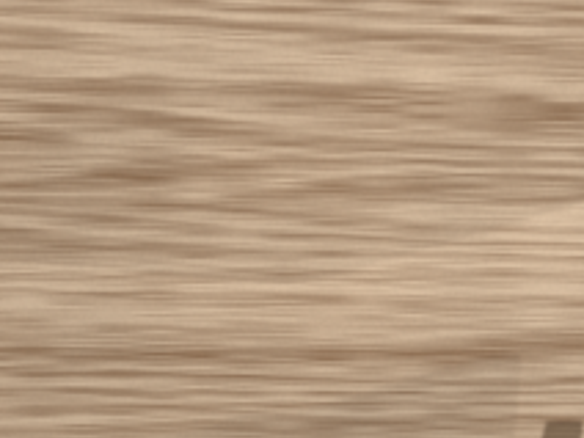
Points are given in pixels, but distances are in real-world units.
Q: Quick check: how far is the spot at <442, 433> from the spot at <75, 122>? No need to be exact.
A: 3 inches
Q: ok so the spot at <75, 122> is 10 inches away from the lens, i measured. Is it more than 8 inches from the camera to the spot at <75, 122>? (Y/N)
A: Y
